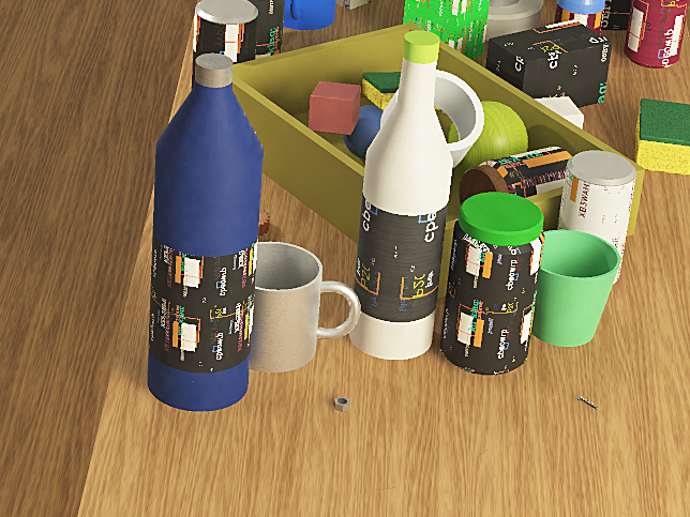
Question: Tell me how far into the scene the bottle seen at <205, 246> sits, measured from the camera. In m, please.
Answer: Approximately 1.81 m.

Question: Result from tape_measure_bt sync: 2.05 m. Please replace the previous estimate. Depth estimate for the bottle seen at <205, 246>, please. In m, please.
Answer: Depth: 2.05 m.

